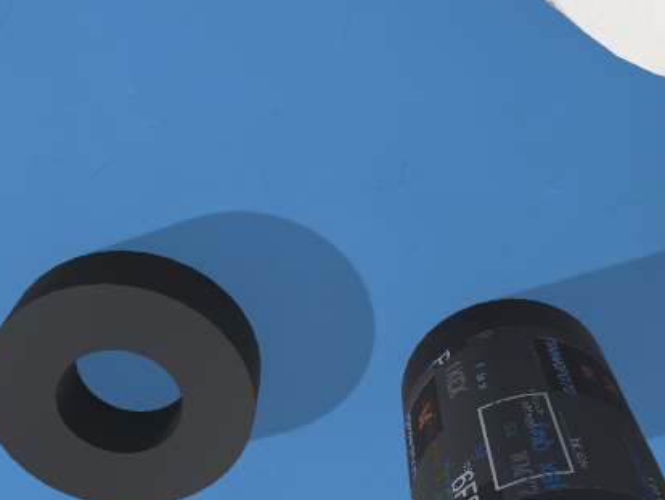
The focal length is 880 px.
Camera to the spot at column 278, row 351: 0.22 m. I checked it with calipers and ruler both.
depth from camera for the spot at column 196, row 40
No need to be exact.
0.19 m

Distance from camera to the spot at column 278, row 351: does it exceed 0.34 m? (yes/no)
no

